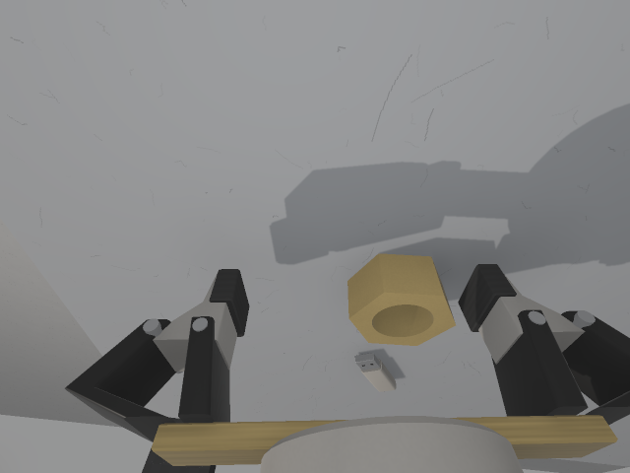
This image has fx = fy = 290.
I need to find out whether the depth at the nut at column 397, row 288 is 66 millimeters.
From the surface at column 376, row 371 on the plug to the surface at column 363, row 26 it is 179 millimeters.
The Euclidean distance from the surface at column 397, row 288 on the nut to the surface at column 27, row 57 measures 133 millimeters.
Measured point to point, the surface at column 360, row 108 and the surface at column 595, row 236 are 105 millimeters apart.
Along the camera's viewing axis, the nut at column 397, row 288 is 111 millimeters out.
